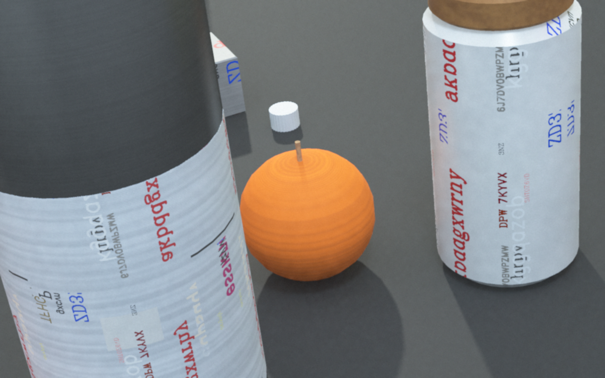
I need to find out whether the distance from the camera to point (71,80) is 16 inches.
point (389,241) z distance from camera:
23 inches.
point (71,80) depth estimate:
13 inches.
